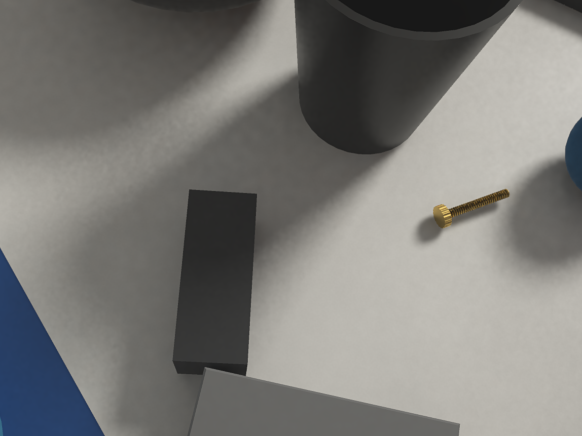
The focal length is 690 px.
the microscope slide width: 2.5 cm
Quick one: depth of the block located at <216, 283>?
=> I'd say 24.1 cm.
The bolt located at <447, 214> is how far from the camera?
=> Around 27.7 cm.
